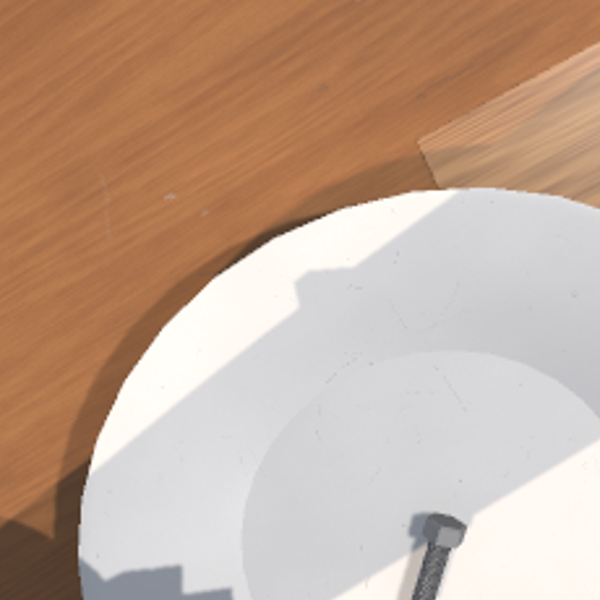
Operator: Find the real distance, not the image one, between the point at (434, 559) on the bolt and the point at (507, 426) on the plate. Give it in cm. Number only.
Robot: 3.8
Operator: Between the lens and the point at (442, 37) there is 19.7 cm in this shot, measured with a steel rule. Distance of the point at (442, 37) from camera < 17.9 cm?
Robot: Nope.
